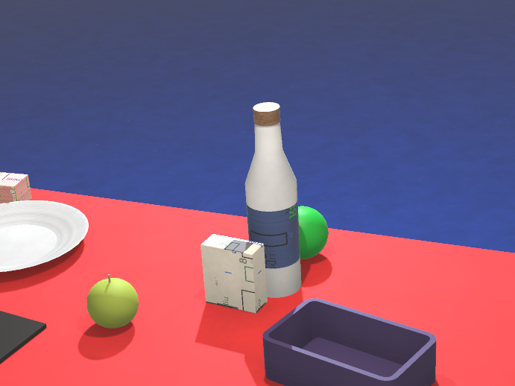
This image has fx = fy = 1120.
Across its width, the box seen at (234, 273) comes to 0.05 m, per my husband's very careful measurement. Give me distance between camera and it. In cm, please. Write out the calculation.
Real span ≈ 5.0 cm (from the question)
Edge pixels: (204, 275), (265, 271)
Span in pixels = √((265 - 204)² + (275 - 271)²) = 61 px
Depth = focal length × real span / span in pixels = 1120 × 5.0 / 61 = 91.8 cm
